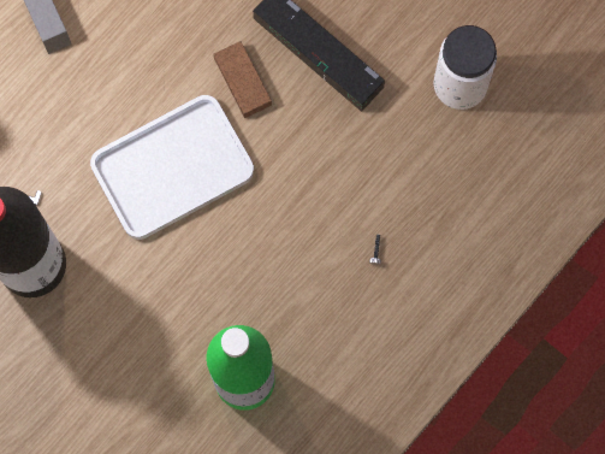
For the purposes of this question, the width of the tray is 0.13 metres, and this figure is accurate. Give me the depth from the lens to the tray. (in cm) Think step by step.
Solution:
True span ≈ 13.0 cm, as given
Opposite edges: (149, 123), (195, 209)
Span in the image = √((195 - 149)² + (209 - 123)²) = 98 px
Focal length ≈ 1800 px
Depth = focal length · true span / span in the image = 1800 · 13.0 / 98 = 238.8 cm
